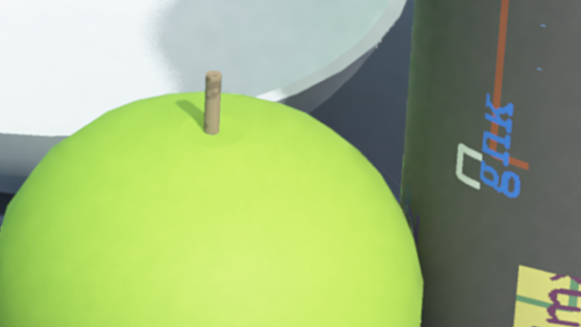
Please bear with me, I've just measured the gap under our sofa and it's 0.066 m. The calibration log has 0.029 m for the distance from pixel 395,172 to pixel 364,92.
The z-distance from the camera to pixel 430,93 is 0.609 m.
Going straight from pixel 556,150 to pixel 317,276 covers 0.042 m.
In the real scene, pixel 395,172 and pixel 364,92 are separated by 0.029 m, point to point.
